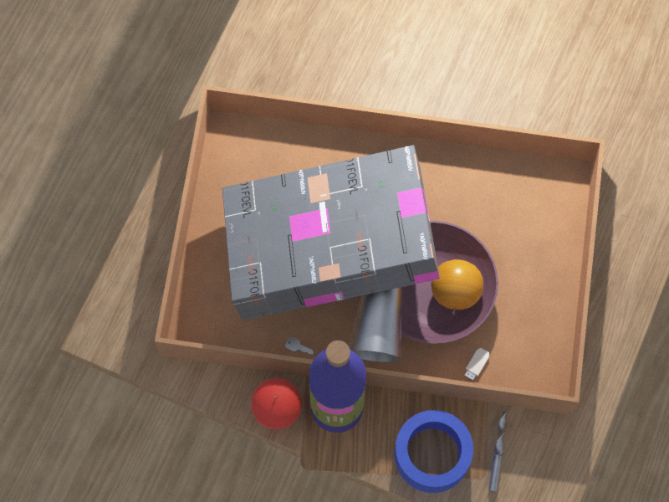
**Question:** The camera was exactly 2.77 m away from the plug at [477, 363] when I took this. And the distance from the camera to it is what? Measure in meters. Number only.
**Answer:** 2.77

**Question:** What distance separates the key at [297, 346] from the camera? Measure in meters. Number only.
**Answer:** 2.79

